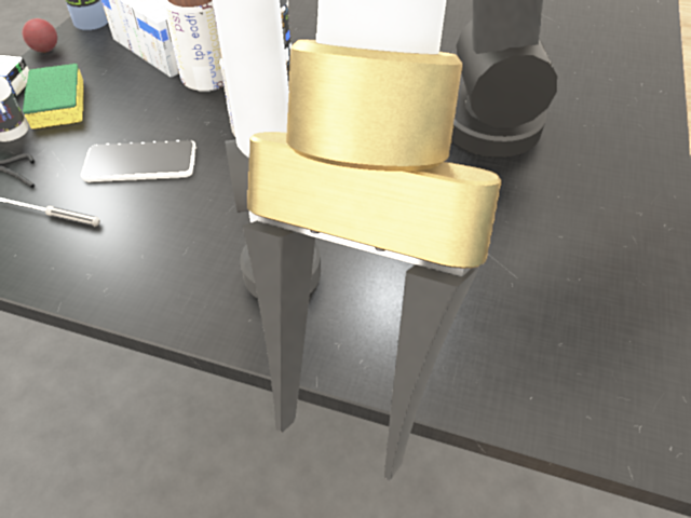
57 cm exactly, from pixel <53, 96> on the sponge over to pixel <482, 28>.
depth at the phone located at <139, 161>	76.9 cm
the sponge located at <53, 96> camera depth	82.3 cm
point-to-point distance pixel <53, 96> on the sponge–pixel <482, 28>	57 cm
